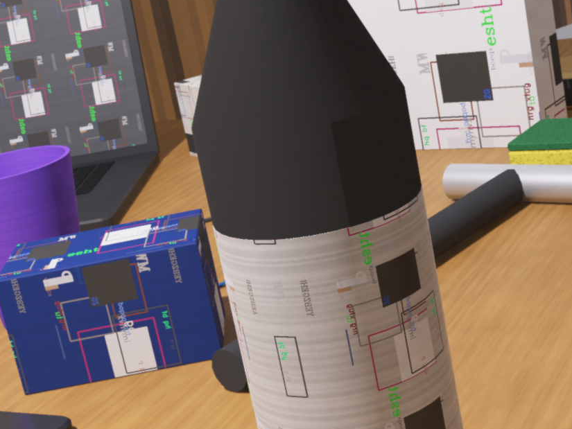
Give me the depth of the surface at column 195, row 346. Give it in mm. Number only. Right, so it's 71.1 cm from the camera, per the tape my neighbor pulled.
711
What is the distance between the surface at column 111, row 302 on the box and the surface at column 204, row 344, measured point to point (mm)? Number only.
59
